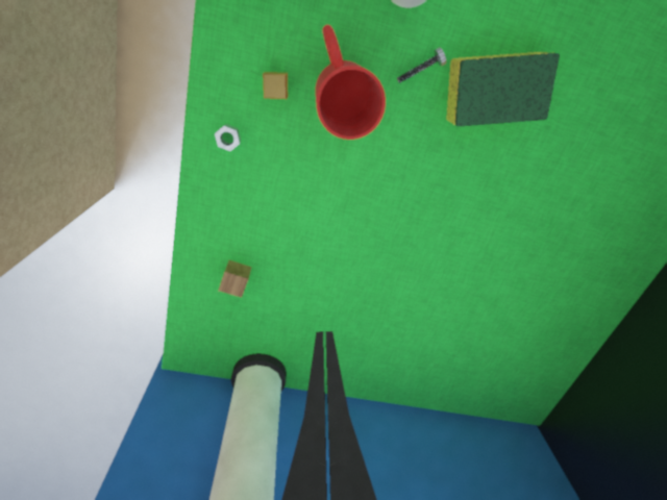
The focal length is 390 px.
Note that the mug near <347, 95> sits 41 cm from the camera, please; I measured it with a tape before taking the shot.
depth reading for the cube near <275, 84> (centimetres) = 38
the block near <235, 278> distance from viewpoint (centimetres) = 48
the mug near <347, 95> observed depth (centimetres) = 41
